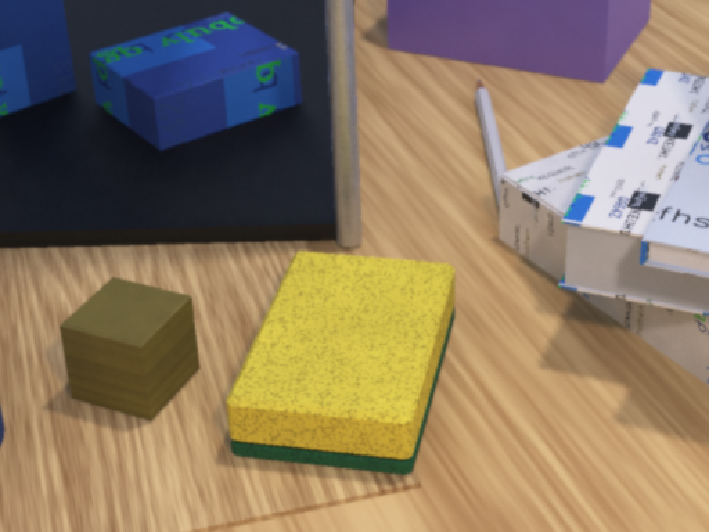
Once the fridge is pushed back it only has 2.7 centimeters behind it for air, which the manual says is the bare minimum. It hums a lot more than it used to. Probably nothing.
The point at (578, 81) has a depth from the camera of 75.4 centimeters.
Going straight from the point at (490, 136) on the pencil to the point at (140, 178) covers 16.6 centimeters.
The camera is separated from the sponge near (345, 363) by 50.7 centimeters.
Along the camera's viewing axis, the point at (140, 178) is 66 centimeters out.
